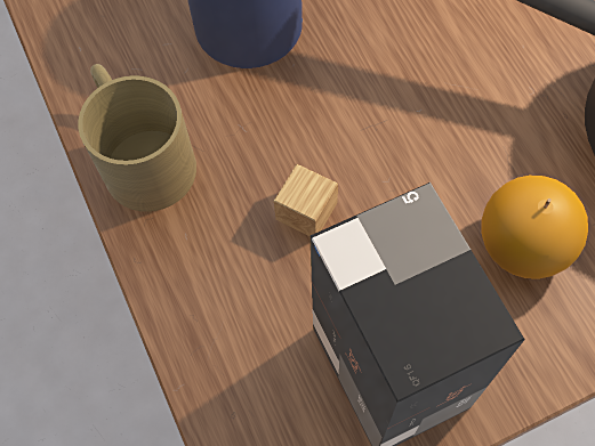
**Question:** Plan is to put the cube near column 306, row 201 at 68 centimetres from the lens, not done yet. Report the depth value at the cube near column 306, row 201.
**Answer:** 59.3 centimetres

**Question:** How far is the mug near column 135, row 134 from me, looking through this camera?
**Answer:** 65.3 centimetres

